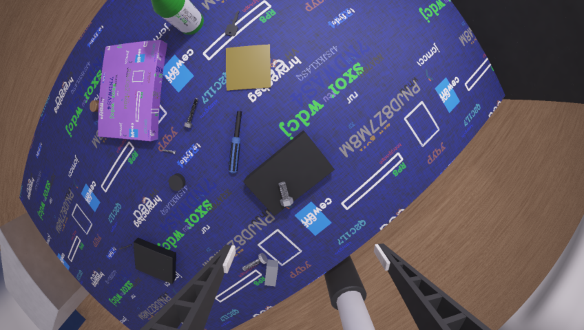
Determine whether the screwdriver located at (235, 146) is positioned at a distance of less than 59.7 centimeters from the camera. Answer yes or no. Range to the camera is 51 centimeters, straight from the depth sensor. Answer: Yes.
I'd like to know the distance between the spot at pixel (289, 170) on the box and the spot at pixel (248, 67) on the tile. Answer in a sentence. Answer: I get 25 centimeters.
